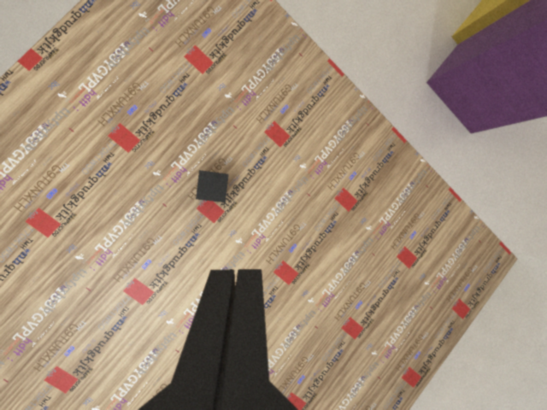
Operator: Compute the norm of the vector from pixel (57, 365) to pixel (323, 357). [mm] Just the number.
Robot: 390
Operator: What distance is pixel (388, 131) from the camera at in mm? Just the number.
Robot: 470
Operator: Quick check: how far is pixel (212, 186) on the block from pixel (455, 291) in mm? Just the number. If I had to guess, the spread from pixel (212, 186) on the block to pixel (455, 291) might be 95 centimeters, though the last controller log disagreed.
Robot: 477
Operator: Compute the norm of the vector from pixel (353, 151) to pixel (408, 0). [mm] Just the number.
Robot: 1566
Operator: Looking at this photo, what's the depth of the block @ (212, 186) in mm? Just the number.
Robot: 376
